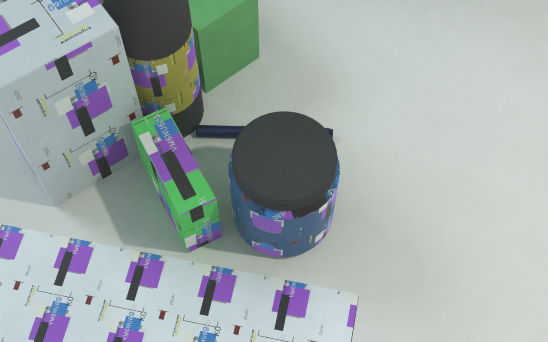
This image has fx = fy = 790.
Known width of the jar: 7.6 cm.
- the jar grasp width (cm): 7.6
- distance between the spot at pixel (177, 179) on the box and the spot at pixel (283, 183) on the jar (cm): 8.1
